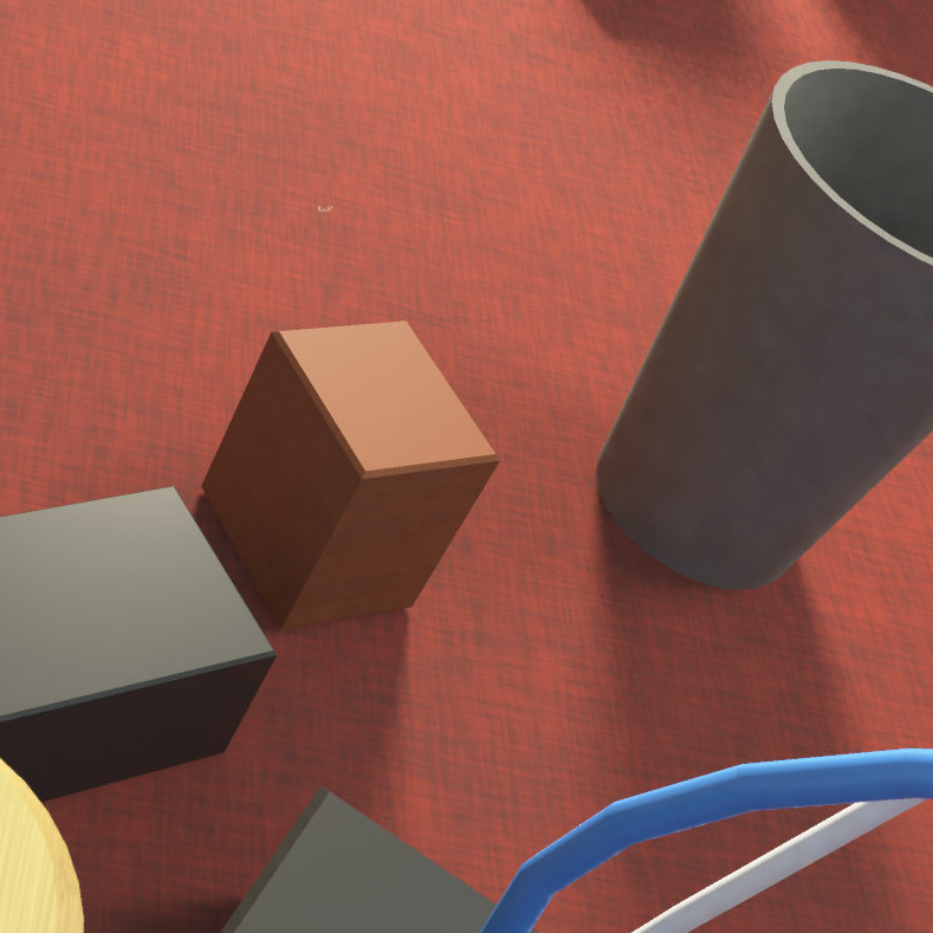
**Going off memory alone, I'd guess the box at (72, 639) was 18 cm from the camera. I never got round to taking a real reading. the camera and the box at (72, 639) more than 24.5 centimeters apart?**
yes

